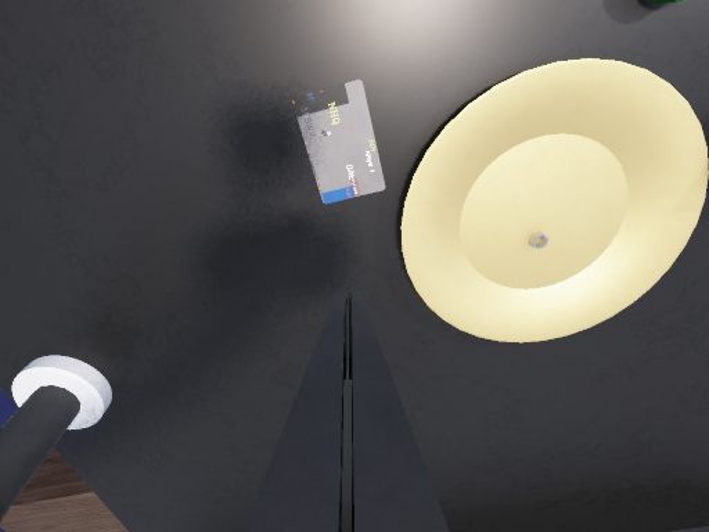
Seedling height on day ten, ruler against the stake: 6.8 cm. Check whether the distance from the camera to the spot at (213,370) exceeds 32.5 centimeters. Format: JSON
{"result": true}

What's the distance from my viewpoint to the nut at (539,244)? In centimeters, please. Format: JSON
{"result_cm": 35.1}

